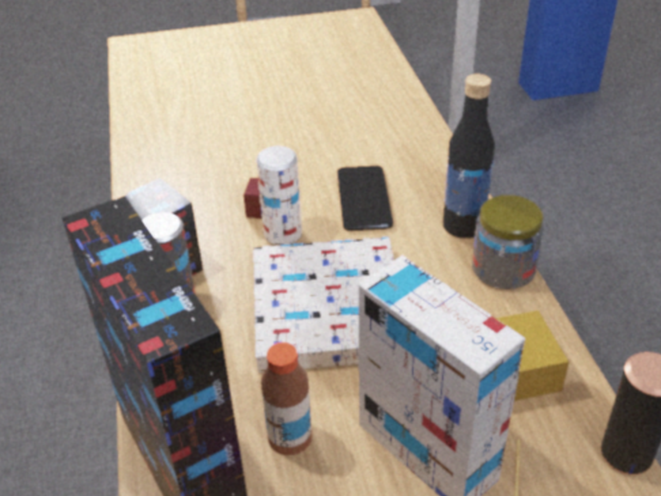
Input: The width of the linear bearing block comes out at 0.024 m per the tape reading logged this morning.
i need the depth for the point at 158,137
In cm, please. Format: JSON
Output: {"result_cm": 132.9}
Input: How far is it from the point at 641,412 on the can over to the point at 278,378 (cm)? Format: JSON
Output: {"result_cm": 34.7}
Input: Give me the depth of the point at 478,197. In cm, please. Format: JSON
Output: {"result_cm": 107.2}
